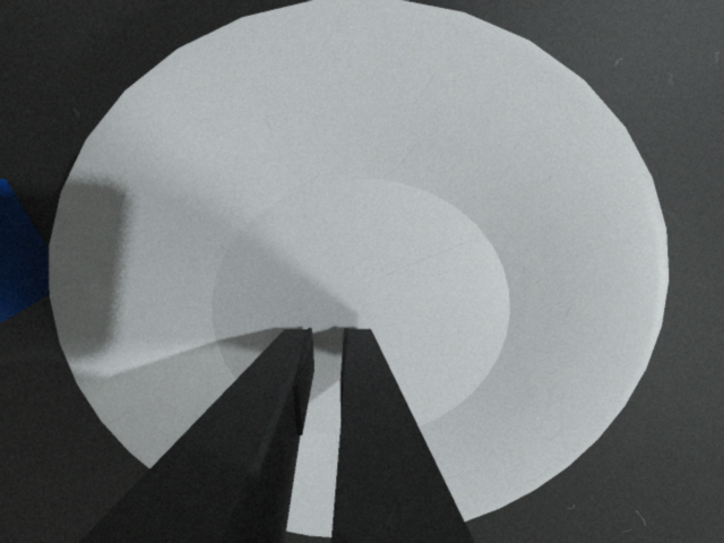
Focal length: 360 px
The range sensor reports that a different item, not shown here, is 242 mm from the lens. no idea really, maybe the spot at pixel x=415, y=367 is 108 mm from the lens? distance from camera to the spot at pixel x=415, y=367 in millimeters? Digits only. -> 126
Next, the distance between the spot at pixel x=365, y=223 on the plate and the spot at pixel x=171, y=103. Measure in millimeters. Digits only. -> 56
